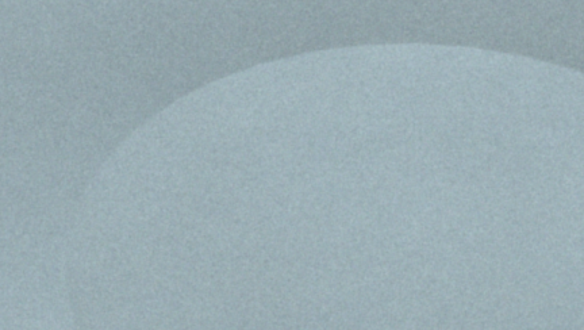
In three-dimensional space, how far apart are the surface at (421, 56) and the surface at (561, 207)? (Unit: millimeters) 58mm.
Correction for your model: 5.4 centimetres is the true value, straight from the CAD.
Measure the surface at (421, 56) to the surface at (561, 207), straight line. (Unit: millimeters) 54mm.
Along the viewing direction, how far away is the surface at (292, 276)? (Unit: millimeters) 274mm.
